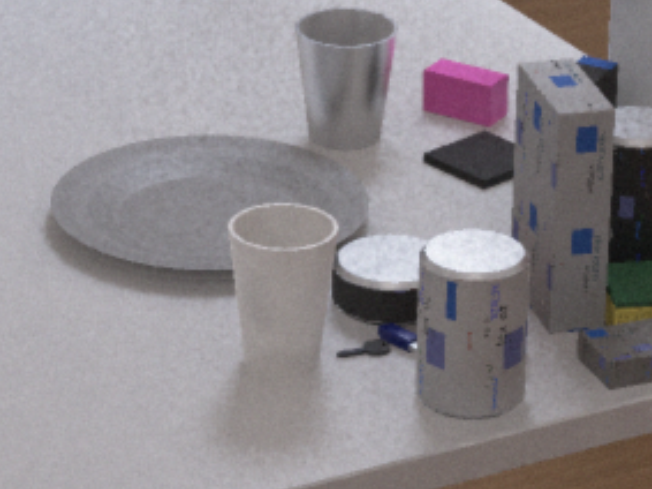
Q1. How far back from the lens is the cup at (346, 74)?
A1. approx. 3.04 metres

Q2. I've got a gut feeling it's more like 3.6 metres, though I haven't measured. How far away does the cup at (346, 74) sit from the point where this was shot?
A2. approx. 3.04 metres

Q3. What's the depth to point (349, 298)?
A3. approx. 2.81 metres

